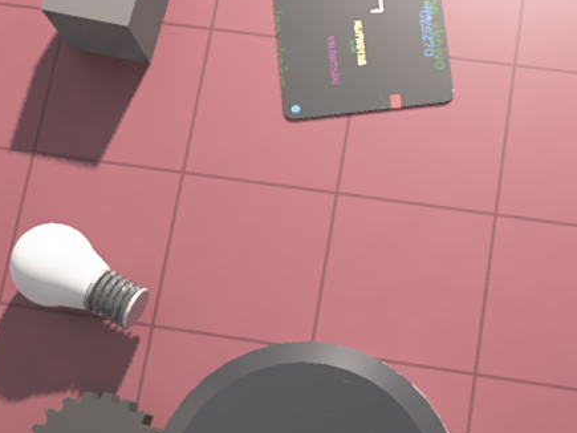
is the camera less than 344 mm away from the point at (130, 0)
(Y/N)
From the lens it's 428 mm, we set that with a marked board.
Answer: N
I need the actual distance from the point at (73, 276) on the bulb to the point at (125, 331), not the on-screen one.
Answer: 37 mm
